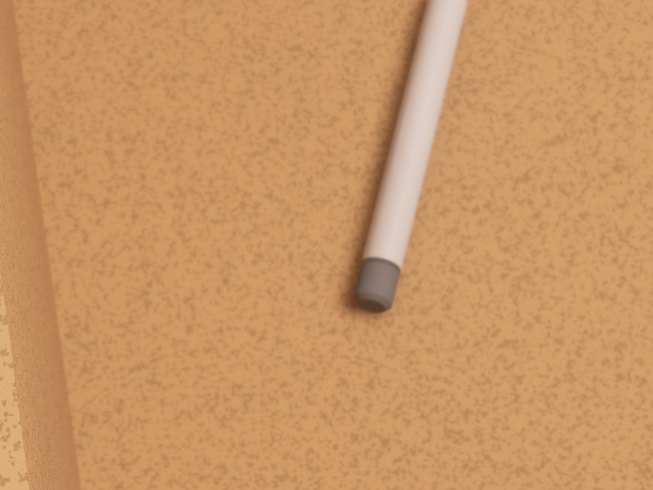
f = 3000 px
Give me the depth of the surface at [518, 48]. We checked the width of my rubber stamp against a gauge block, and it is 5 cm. 62 cm or so.
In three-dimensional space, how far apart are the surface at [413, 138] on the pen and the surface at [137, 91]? About 6 cm, straight-line.
